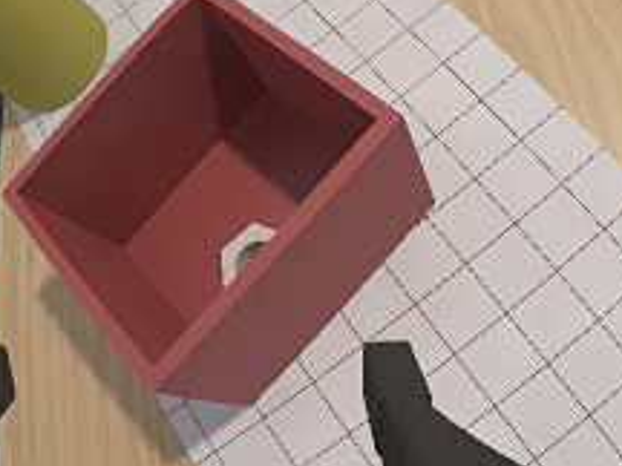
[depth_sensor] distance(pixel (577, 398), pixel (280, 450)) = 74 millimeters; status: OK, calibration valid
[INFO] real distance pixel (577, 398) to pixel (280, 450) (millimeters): 74
